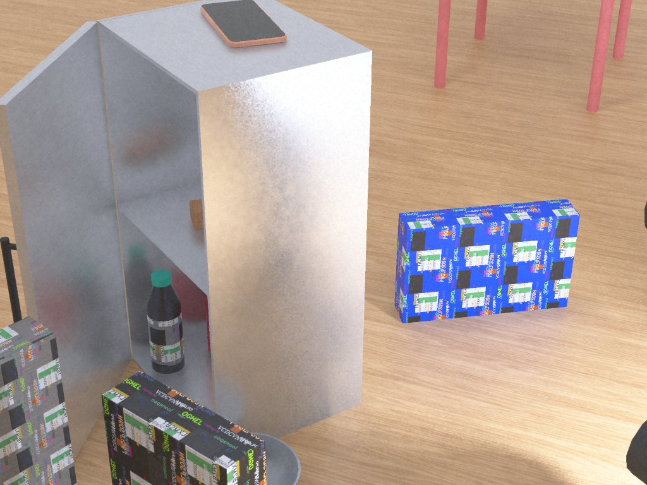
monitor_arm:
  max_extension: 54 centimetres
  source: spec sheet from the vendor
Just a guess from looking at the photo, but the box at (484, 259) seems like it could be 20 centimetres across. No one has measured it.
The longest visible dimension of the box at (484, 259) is 30 centimetres.
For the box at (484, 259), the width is 19 centimetres.
